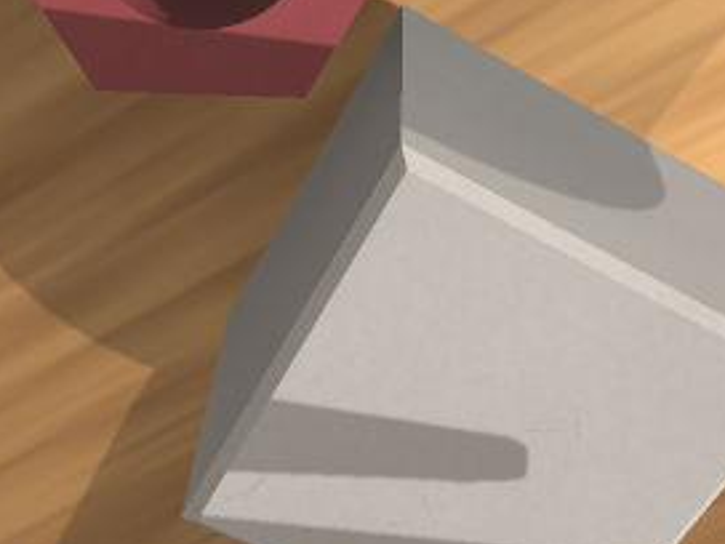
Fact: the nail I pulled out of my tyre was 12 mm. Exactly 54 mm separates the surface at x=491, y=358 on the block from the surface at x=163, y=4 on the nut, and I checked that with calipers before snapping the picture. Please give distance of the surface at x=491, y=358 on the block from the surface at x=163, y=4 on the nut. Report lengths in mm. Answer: 54 mm
